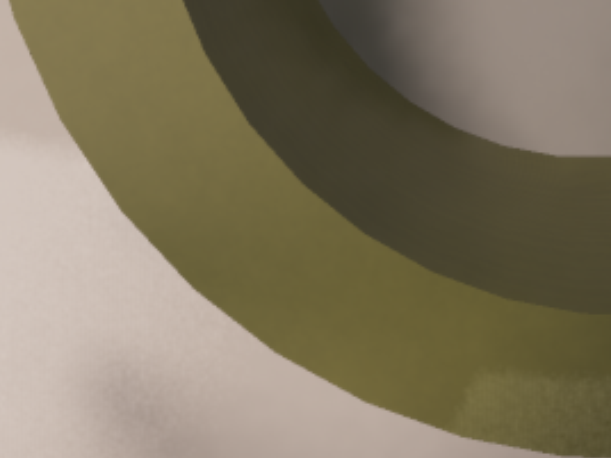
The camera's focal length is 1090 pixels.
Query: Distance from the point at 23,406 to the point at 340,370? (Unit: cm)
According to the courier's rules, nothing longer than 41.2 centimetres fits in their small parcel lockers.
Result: Around 7.8 centimetres.
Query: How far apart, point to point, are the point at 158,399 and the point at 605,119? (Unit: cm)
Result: Straight line: 7.2 centimetres.
